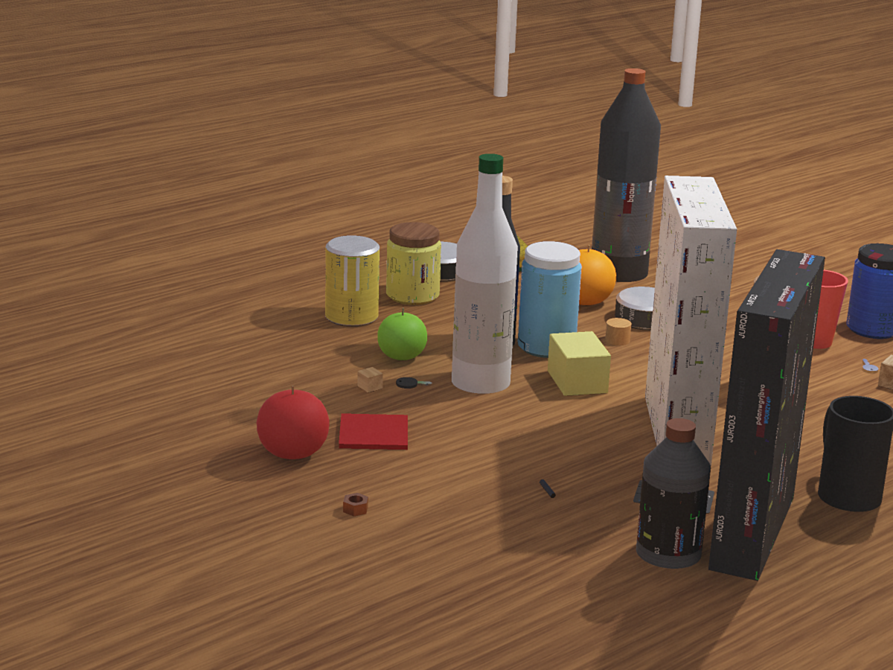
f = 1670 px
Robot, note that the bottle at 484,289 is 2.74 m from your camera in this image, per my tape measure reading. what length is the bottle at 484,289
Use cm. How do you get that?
Distance = 274.0 cm (your figure)
Endpoints: (480, 393), (490, 153)
Size in the image = sqrt((490 - 480)^2 + (393 - 153)^2) = 240 px
True size = distance * size in the image / focal length = 274.0 * 240 / 1670 = 39.4 cm
